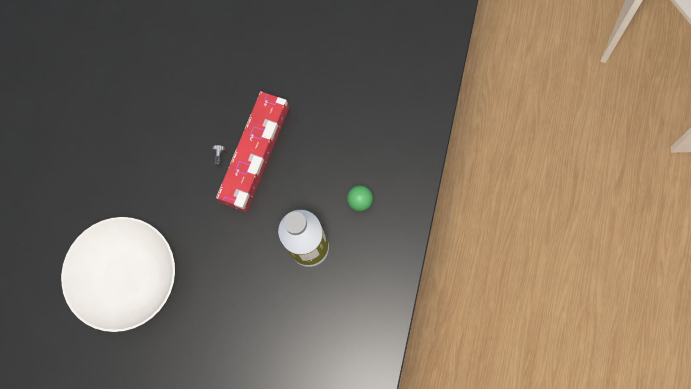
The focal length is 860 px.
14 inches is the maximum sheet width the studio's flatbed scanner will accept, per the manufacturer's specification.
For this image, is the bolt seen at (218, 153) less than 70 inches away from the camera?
yes
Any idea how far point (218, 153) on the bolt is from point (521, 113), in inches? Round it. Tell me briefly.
Roughly 40 inches in a straight line.
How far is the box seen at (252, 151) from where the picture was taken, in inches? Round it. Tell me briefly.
I'd estimate 53 inches.
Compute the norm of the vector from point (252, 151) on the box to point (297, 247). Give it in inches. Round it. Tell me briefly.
Just about 9 inches.
